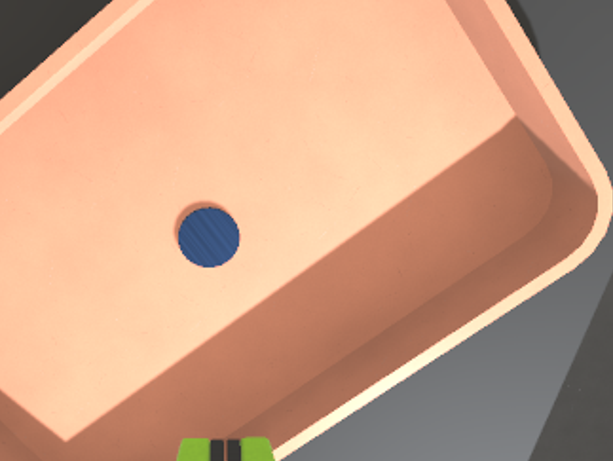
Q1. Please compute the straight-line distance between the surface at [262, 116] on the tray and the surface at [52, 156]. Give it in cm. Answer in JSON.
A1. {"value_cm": 8}

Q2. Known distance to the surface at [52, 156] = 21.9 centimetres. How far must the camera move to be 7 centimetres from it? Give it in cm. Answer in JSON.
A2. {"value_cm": 14.9}

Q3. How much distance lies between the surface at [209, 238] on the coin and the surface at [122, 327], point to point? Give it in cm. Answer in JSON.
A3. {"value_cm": 5.1}

